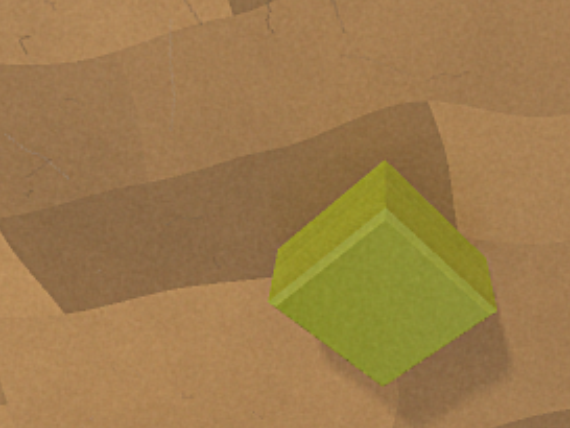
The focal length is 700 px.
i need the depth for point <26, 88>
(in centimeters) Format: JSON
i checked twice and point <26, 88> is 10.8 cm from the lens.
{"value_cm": 10.8}
